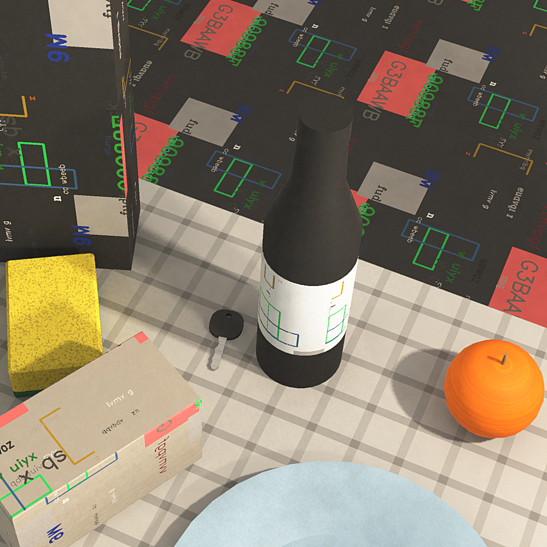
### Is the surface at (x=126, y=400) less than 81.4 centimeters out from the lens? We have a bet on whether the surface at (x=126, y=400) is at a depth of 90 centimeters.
yep

